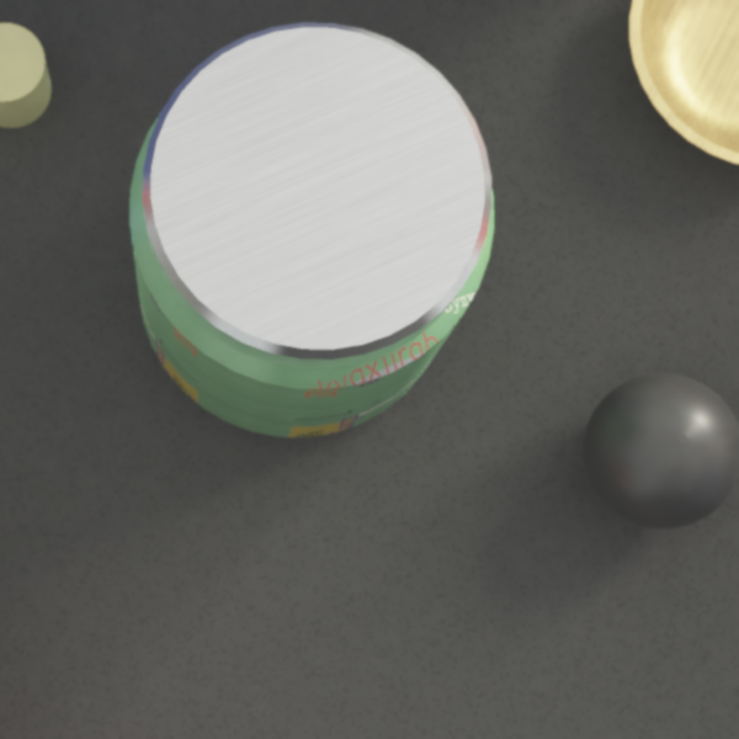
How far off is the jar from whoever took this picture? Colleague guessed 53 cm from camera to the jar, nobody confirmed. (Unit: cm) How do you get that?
Real size: about 8.7 cm
Endpoints: (133, 251), (492, 206)
Size in the image = sqrt((492 - 133)^2 + (251 - 206)^2) = 362 px
Focal length: about 1760 px
Depth = focal length * real size / size in the image = 1760 * 8.7 / 362 = 42.3 cm
